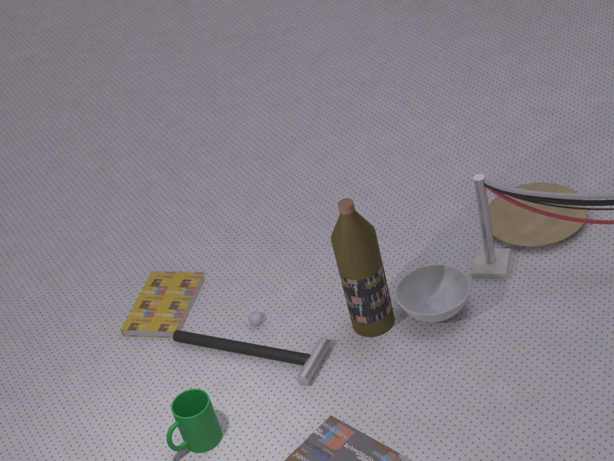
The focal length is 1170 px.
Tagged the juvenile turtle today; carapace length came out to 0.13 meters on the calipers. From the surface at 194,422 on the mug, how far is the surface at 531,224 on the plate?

0.87 meters

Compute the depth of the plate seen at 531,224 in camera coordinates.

2.53 meters

